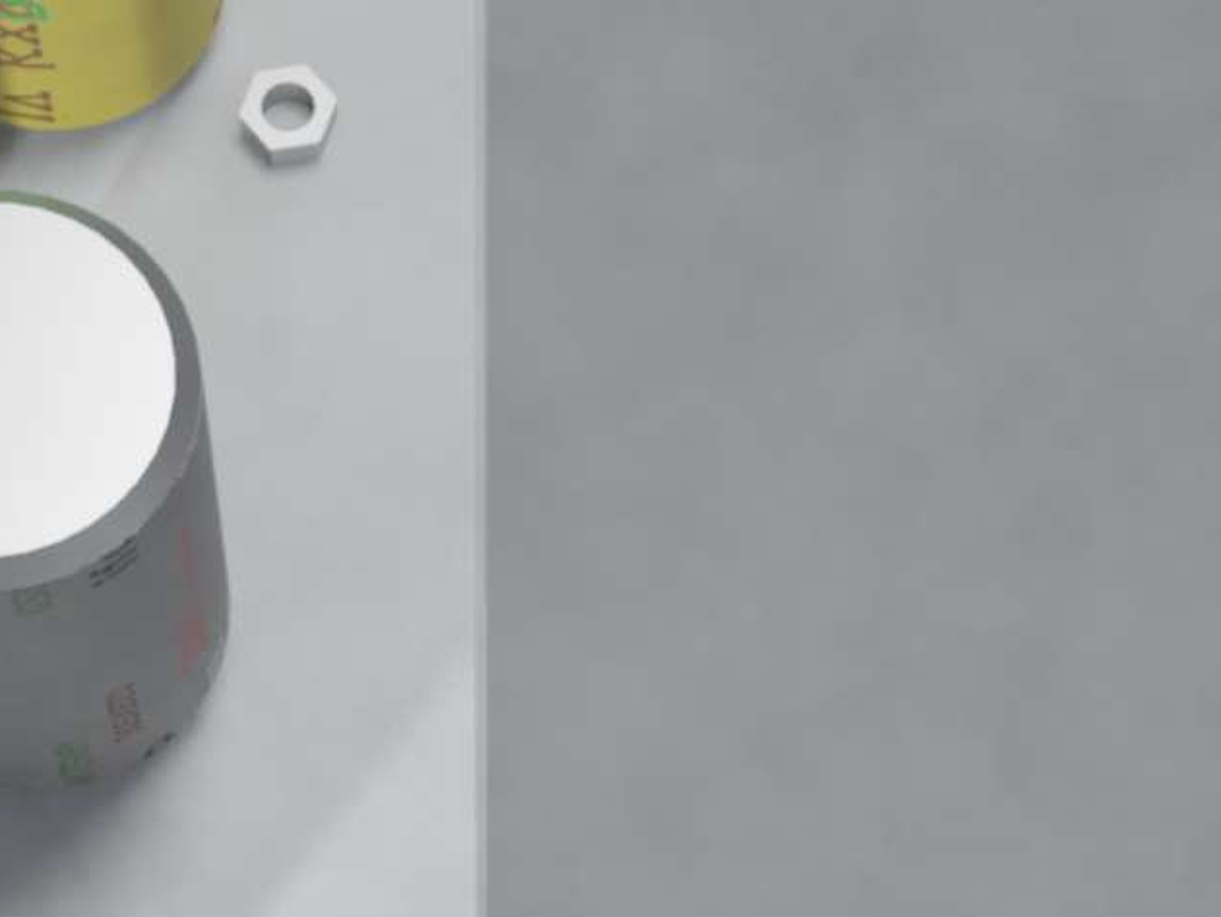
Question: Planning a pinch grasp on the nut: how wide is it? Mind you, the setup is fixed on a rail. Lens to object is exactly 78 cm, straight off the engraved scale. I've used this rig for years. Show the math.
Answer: Distance from the camera = 78.0 cm, as given
Edge pixels: (241, 123), (335, 108)
Span in the image = √((335 - 241)² + (123 - 108)²) = 95 px
Focal length ≈ 4180 px
True span = distance from the camera · span in the image / focal length = 78.0 · 95 / 4180 = 1.8 cm
